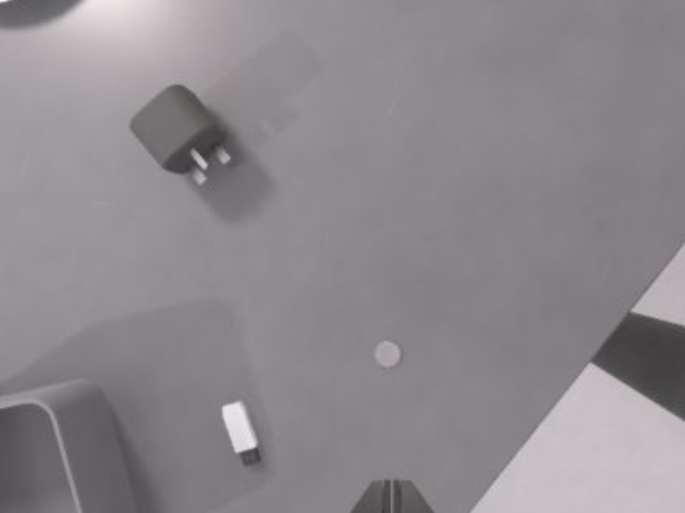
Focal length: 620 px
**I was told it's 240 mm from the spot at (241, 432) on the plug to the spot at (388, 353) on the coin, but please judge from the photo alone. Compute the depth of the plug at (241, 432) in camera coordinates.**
448 mm.

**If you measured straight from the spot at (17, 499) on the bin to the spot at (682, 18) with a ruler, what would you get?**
590 mm.

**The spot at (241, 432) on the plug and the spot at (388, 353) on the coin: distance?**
121 mm.

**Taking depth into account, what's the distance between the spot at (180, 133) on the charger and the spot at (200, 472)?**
244 mm.

